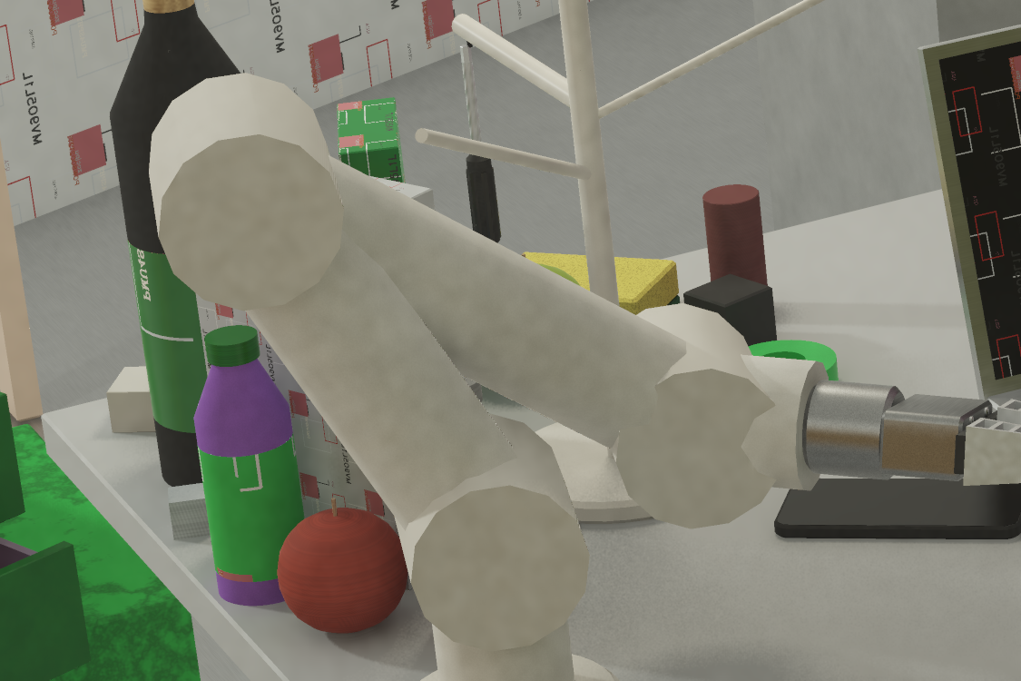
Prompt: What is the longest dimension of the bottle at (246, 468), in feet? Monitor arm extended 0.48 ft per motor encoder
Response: My estimate is 0.5 ft.

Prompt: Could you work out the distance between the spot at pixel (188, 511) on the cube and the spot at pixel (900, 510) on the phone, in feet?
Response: That's roughly 1.4 ft.

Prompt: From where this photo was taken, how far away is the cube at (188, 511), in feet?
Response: Around 9.1 ft.

